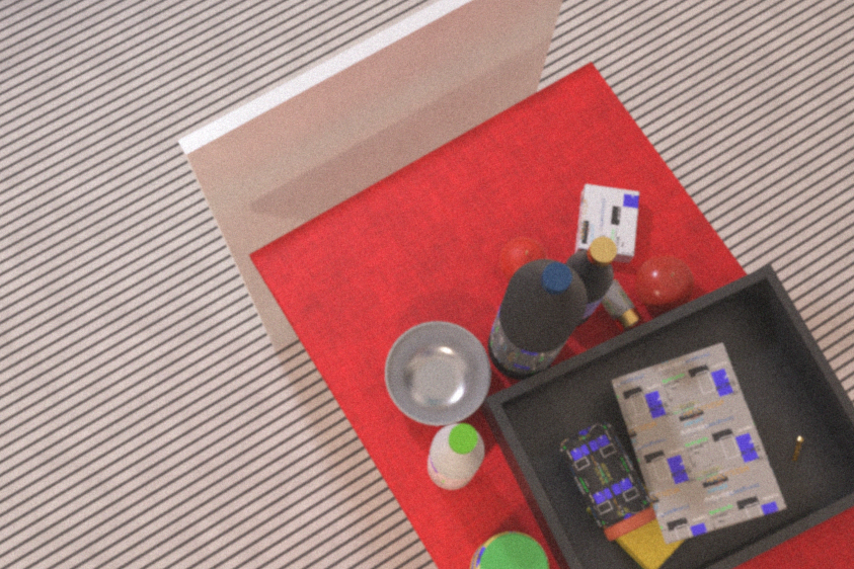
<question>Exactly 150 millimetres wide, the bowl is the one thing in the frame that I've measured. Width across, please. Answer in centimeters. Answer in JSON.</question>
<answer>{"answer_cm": 15}</answer>
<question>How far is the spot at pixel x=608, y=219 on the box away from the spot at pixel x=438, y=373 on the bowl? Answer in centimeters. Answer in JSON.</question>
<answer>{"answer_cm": 34.7}</answer>
